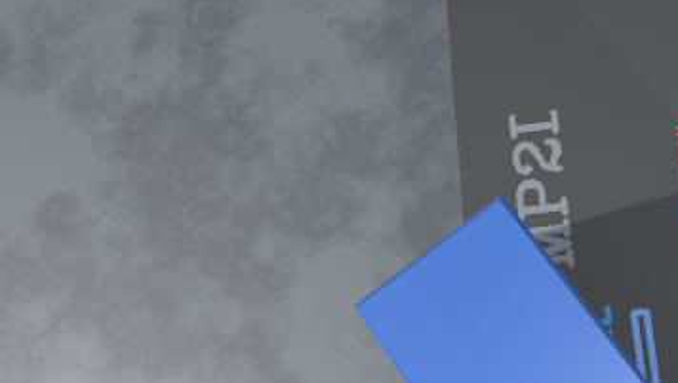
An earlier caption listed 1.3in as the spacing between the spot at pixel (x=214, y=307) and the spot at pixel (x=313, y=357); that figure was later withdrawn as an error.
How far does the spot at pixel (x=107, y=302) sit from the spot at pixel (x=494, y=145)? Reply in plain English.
About 5.8in, straight-line.
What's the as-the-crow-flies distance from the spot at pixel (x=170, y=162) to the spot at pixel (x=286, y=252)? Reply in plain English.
2.3in
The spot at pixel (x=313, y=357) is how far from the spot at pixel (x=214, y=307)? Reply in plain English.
About 1.6in, straight-line.
